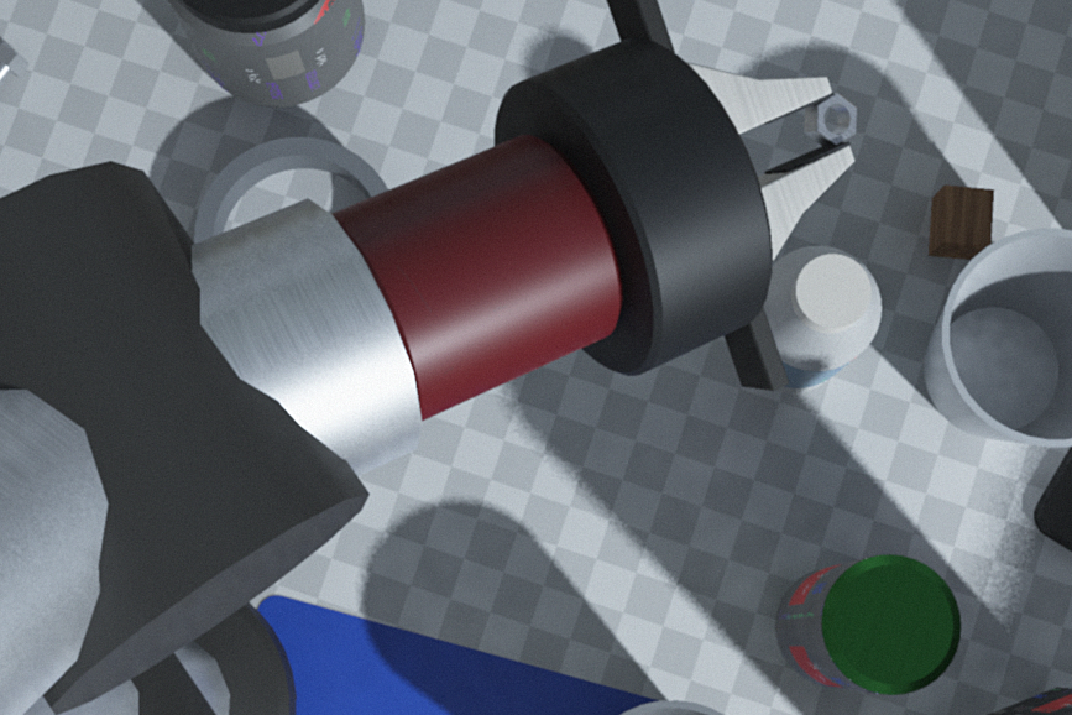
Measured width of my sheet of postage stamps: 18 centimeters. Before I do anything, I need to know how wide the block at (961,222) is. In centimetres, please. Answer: Around 2.7 centimeters, I'd say.
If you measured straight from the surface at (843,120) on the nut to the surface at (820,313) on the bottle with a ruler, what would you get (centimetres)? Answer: 22.4 centimeters
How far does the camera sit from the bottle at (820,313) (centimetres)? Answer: Somewhere near 74.3 centimeters.
